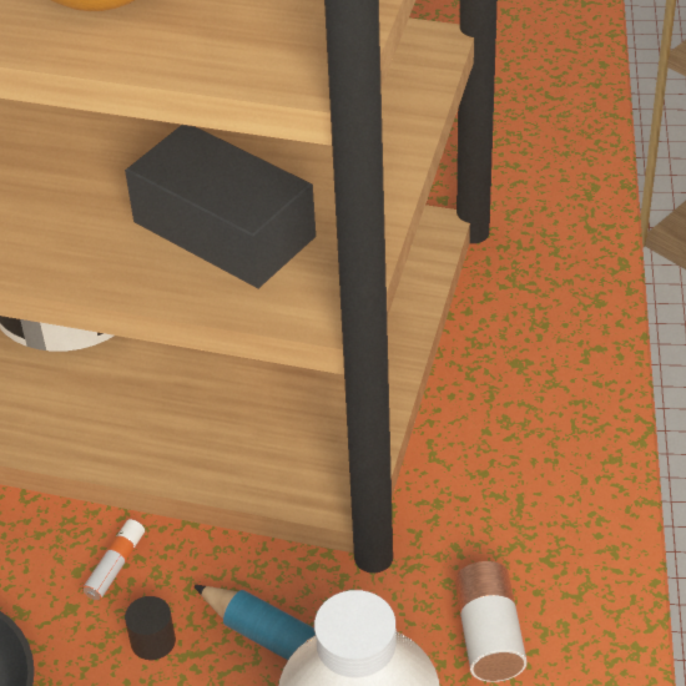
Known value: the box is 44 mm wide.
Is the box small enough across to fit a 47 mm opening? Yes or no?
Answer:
Yes
